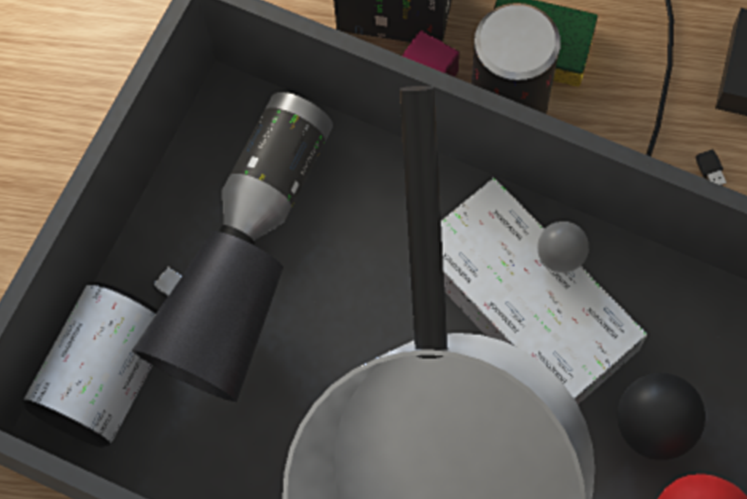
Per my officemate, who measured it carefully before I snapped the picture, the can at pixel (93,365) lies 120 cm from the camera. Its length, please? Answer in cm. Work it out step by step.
Depth = 120.0 cm (your figure)
Endpoints: (62, 431), (134, 294)
Span in the image = √((134 − 62)² + (431 − 294)²) = 155 px
Focal length ≈ 1430 px
Physical span = depth × span in the image ÷ focal length = 120.0 × 155 ÷ 1430 = 13.0 cm
